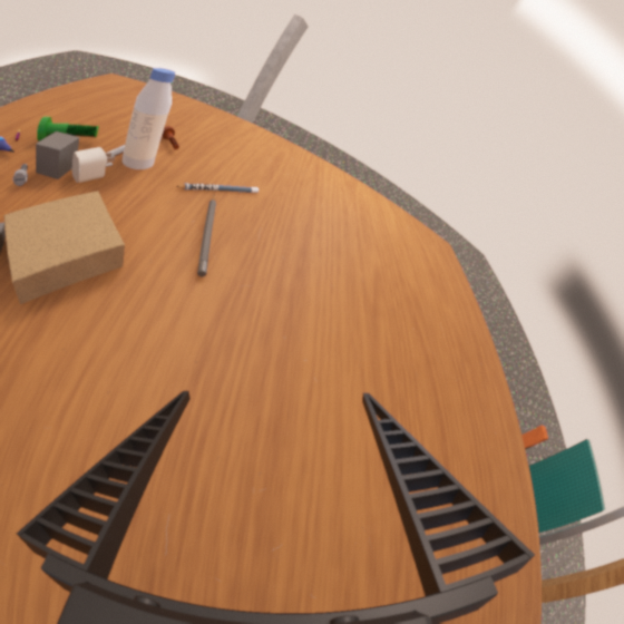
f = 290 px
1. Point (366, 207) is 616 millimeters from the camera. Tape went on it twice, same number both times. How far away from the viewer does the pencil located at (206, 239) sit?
291 millimeters
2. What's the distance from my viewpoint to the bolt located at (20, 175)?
186 millimeters
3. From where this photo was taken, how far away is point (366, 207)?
616 millimeters
